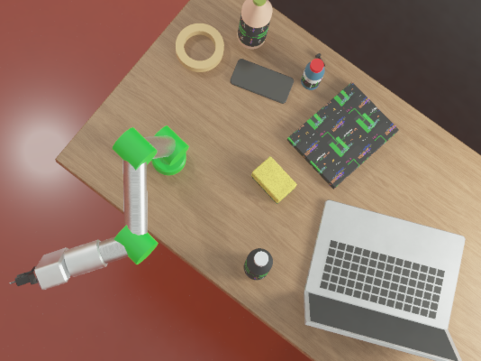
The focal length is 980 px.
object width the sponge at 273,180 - 0.2 feet.
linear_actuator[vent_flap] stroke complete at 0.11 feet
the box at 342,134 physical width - 0.7 feet.
